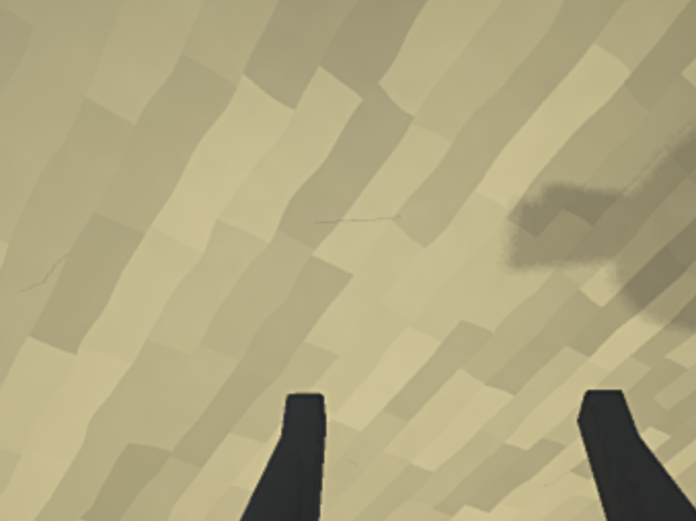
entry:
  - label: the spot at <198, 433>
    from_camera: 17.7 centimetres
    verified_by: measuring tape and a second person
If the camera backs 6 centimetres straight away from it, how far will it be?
23.7 centimetres
